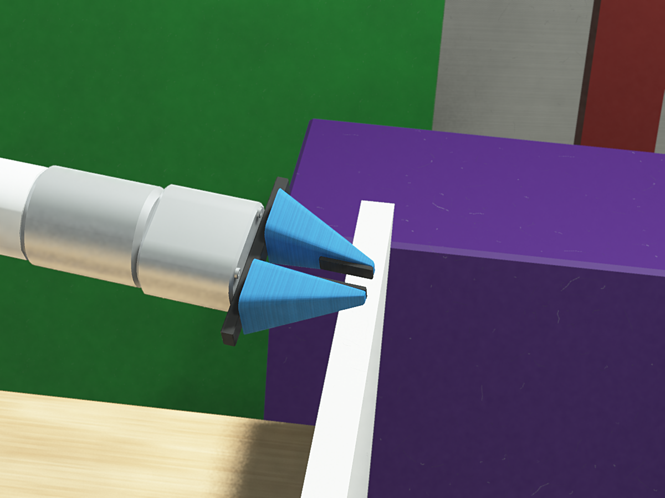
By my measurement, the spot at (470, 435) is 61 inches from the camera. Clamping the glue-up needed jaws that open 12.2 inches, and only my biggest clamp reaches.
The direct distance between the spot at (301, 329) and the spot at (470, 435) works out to 7.2 inches.
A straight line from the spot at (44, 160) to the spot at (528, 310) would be 27.4 inches long.
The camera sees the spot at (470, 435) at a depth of 61 inches.
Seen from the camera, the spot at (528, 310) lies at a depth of 58.6 inches.
